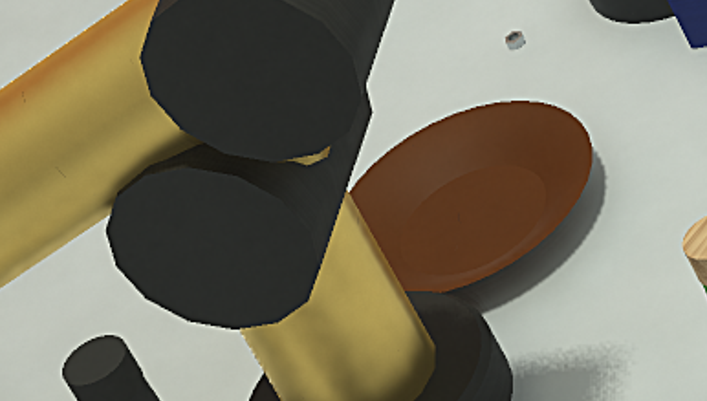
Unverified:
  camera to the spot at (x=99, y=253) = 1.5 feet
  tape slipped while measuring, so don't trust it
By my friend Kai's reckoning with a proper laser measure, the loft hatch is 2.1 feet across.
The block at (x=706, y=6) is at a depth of 8.4 feet.
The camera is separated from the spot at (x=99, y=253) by 8.8 feet.
